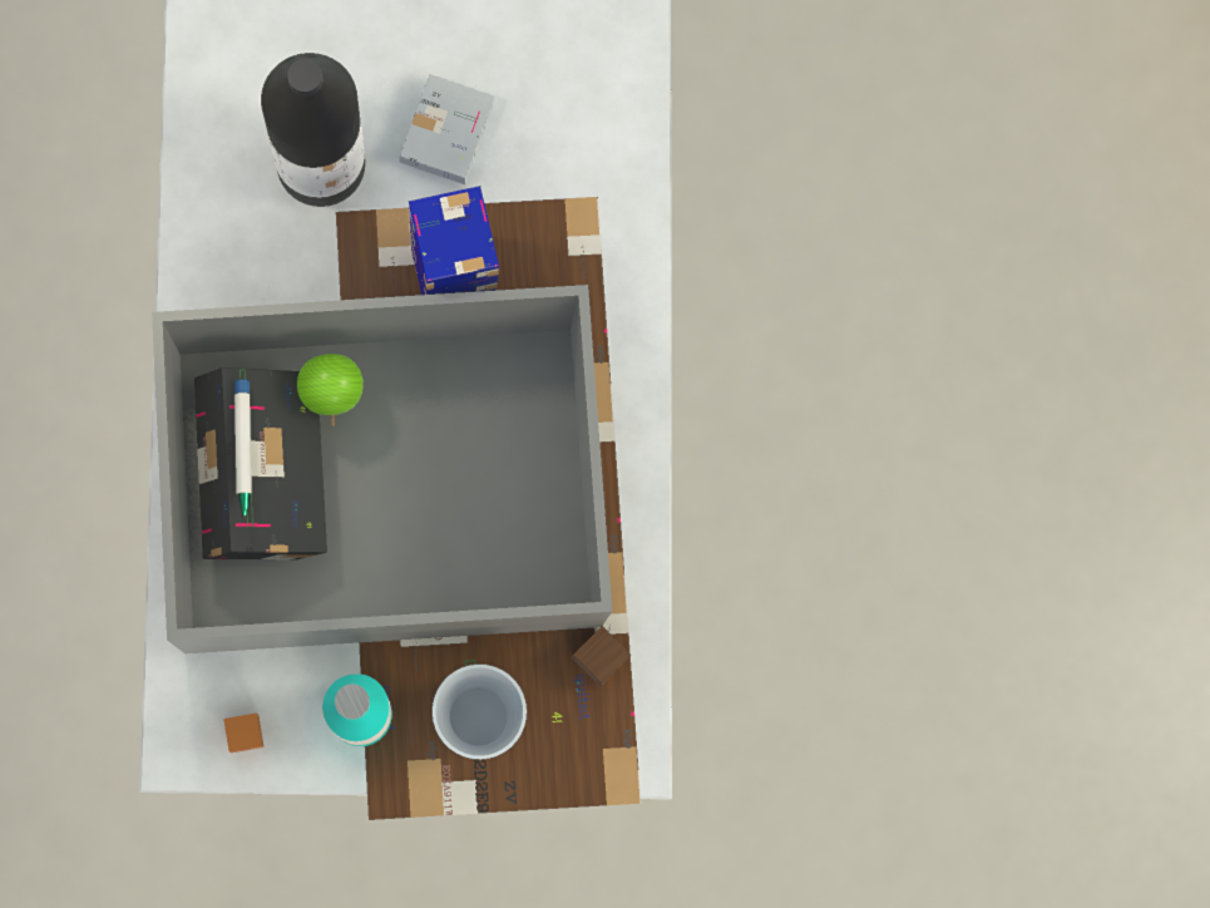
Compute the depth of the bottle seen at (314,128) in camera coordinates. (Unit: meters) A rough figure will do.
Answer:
2.4 metres
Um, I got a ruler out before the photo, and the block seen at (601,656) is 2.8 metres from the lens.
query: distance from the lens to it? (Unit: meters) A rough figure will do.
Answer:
2.8 metres
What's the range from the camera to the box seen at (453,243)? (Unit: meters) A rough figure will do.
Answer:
2.7 metres
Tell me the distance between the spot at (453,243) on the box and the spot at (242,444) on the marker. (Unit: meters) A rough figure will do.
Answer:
0.3 metres
